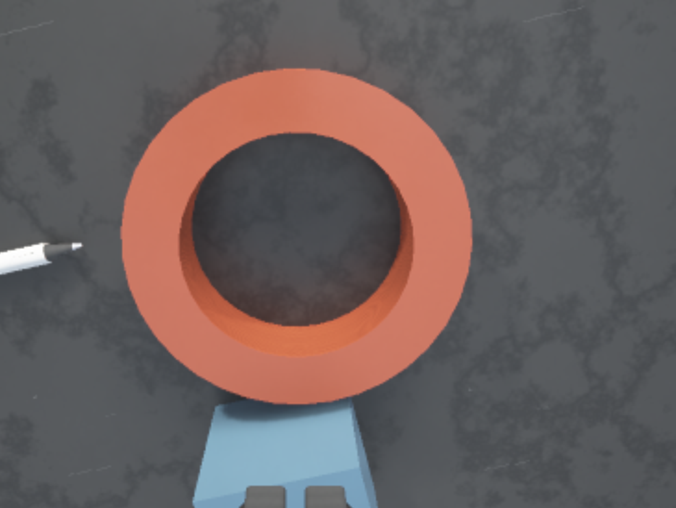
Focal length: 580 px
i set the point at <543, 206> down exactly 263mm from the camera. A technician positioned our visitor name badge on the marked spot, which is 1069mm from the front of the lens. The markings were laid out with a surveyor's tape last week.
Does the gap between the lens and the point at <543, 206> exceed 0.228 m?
yes
